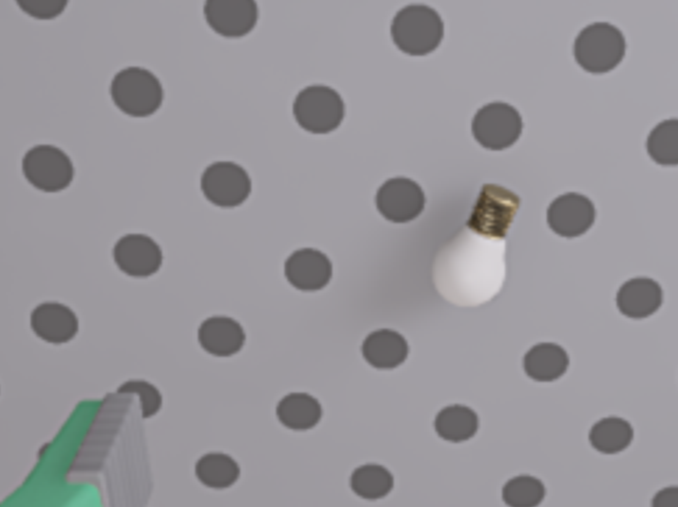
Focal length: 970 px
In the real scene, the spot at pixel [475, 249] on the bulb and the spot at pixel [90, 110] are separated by 11.3 centimetres, point to point.
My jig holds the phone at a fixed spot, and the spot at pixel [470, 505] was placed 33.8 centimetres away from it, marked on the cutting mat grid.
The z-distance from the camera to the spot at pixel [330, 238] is 29.8 centimetres.
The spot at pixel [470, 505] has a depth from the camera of 33.8 centimetres.
